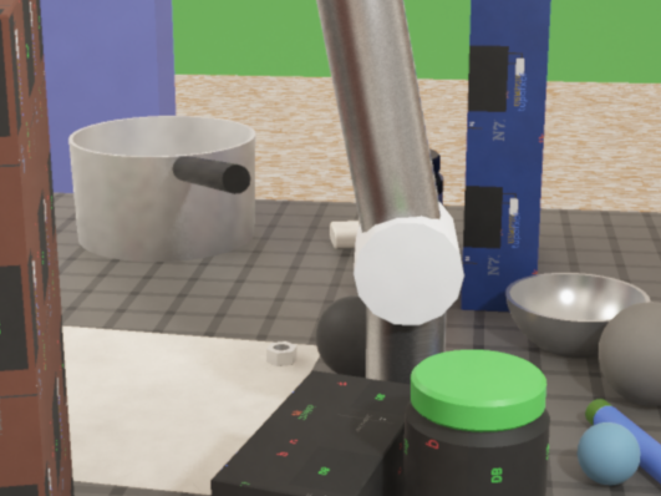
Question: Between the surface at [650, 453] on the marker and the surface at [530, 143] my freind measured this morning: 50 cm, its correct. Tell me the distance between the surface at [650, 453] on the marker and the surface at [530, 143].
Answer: 50 cm.

